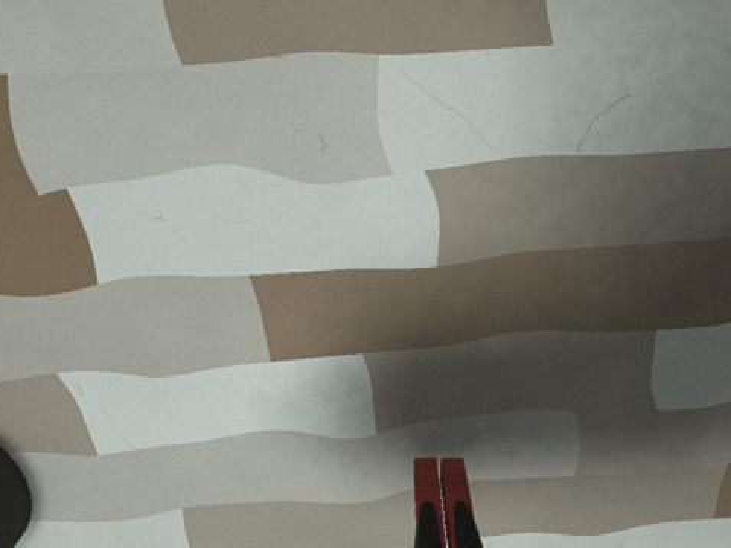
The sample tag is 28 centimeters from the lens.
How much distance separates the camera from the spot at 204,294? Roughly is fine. Approximately 16 centimeters
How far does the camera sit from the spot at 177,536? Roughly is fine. Approximately 19 centimeters
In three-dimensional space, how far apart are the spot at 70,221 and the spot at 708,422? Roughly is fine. Approximately 20 centimeters
